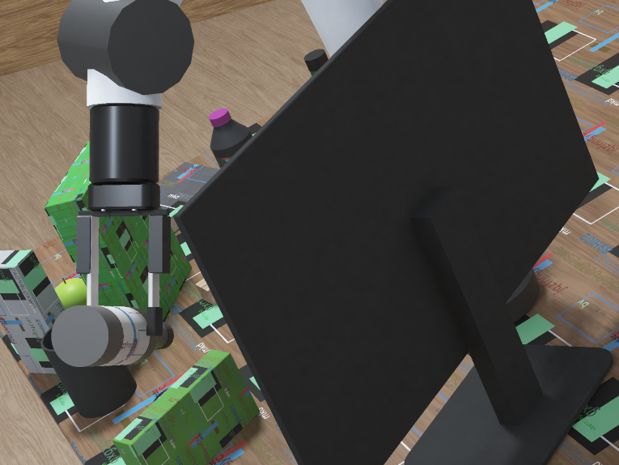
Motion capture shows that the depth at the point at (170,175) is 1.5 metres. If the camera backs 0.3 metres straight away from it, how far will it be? That comes to 1.8 metres.
